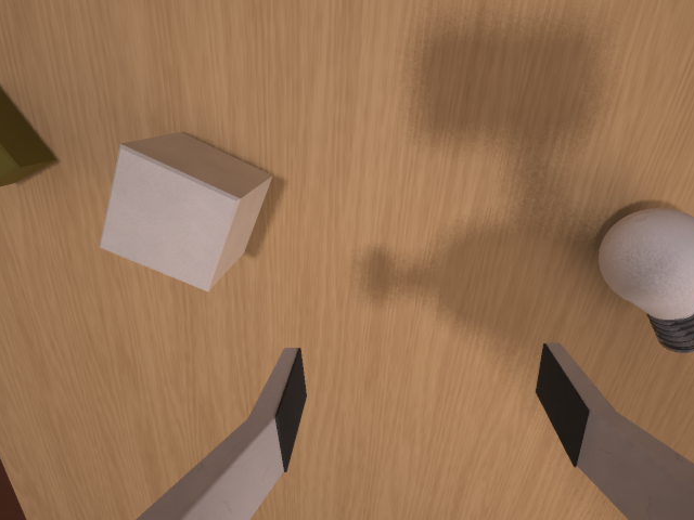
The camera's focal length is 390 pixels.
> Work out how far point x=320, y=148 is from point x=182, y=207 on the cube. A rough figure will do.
about 7 cm
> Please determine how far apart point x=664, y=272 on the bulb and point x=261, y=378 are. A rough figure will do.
about 24 cm
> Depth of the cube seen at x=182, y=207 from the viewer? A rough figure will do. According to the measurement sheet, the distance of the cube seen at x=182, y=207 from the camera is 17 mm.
It looks closer to 17 cm, so I'd double-check that 17 mm.
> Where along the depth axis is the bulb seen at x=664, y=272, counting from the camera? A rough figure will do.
about 16 cm
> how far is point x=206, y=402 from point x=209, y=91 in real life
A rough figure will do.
about 21 cm
